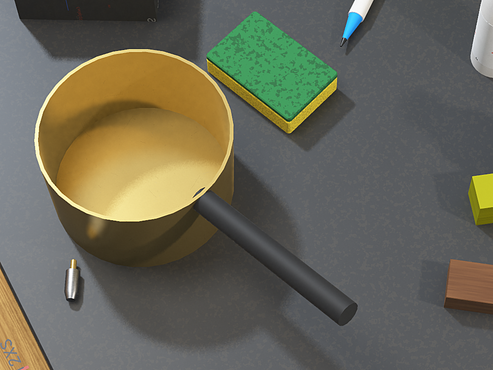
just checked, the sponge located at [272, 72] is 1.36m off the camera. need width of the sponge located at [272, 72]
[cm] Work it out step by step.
Distance from the camera: about 136.0 cm (from the question)
Edges: (247, 102), (295, 40)
Size in the image = sqrt((295 - 247)^2 + (102 - 40)^2) = 78 px
Focal length: about 1460 px
Real size = distance from the camera * size in the image / focal length = 136.0 * 78 / 1460 = 7.3 cm
